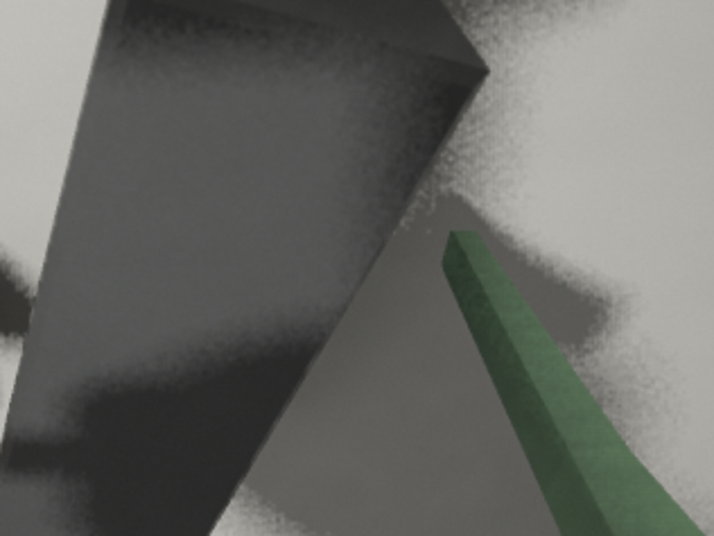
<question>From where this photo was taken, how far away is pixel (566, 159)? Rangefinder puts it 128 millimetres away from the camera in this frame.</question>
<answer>The depth of pixel (566, 159) is 128 millimetres.</answer>
